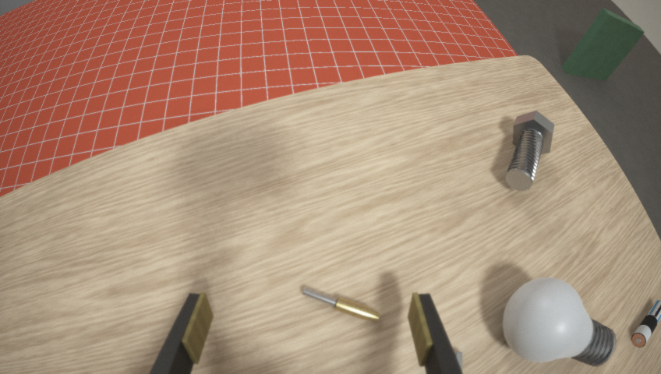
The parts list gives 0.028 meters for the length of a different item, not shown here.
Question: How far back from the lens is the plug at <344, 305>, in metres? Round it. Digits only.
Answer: 0.15

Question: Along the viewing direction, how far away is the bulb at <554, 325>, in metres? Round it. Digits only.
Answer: 0.12

